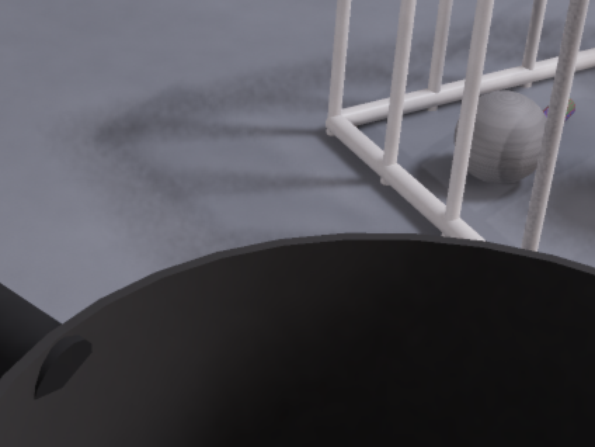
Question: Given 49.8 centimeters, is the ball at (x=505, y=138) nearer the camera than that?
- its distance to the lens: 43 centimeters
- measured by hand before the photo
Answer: Yes.

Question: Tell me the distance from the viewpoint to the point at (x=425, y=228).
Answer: 42.6 centimeters.

